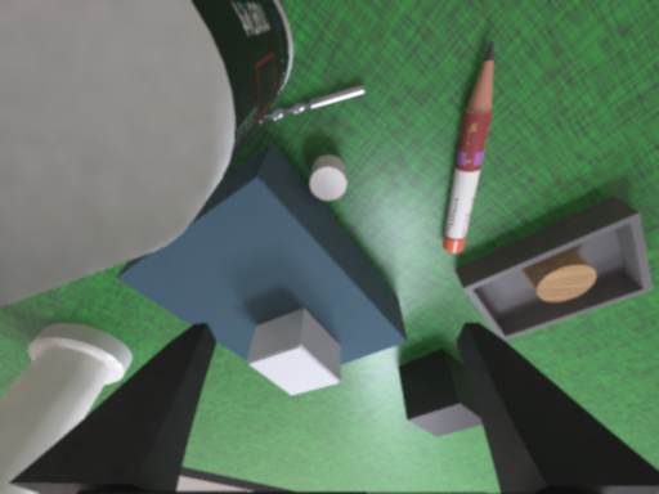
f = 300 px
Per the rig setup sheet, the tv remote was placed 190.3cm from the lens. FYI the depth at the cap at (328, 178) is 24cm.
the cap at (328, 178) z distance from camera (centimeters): 24
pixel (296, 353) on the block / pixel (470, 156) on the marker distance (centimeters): 21.3
